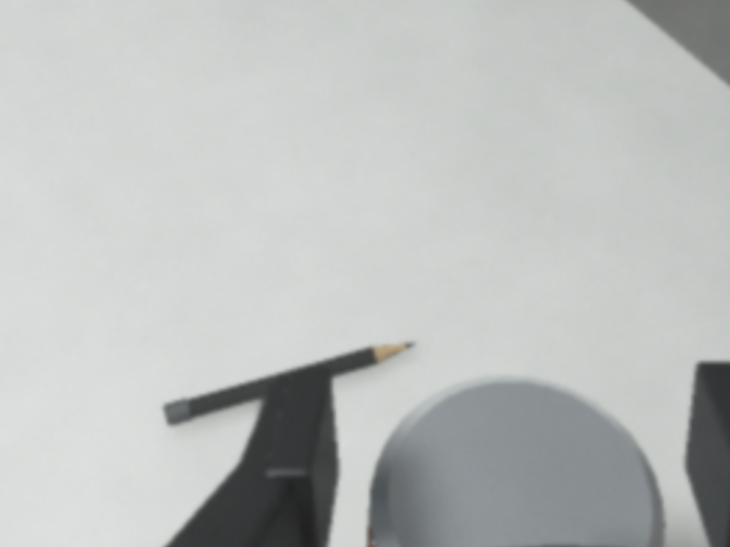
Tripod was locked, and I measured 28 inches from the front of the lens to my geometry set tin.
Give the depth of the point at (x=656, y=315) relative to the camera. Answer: 16 inches
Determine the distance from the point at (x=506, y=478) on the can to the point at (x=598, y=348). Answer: 7 inches
